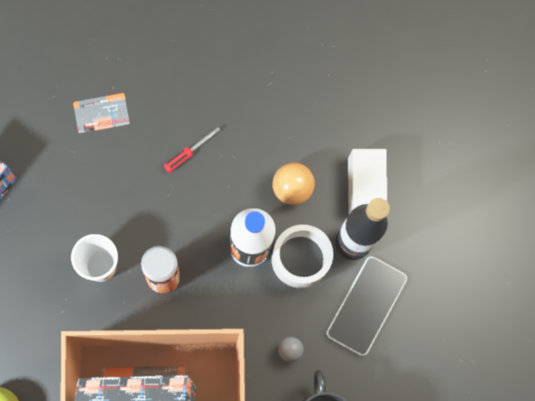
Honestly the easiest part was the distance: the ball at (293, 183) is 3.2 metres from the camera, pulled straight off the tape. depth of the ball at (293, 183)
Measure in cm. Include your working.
Distance from the camera = 320.0 cm (given)
Answer: 320.0 cm
